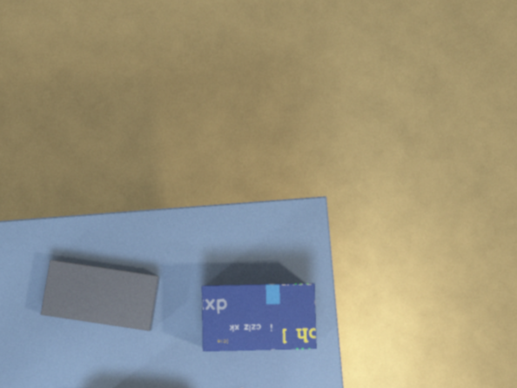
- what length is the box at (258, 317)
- 4.5 inches
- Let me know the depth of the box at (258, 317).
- 35.6 inches
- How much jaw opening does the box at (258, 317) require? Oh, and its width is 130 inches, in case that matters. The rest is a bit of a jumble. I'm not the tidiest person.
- Roughly 2.6 inches. The 130 inches figure must have the wrong number or unit.
